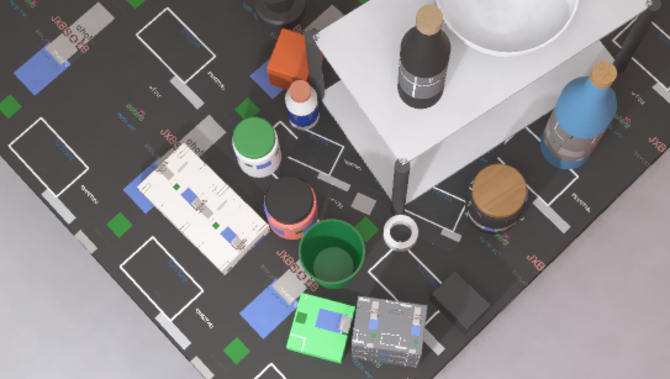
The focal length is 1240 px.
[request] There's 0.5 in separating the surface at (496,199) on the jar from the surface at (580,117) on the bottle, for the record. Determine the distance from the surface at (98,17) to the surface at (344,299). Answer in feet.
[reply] Around 1.9ft.
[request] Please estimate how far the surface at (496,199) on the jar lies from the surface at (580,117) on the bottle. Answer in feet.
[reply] About 0.5ft, going by the photo. Is 0.5 in a typo?
